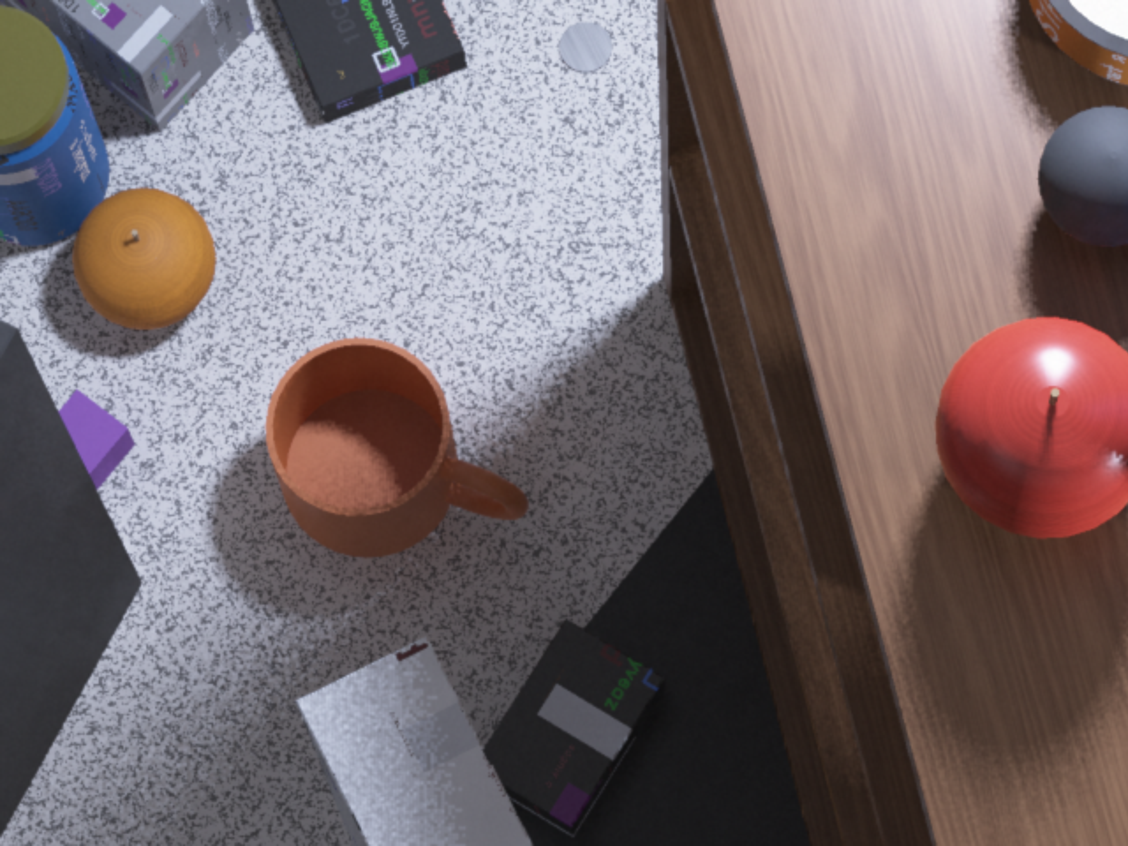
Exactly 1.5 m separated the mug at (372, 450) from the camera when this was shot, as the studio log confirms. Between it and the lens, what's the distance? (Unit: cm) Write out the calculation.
Depth ≈ 150.0 cm (as stated)
There's nothing to calculate: the depth is 150.0 cm.
